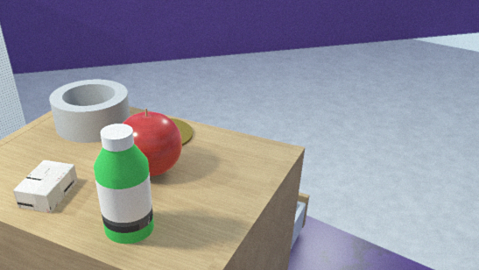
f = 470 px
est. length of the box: 7.3 cm
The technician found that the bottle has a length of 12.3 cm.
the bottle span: 12.3 cm
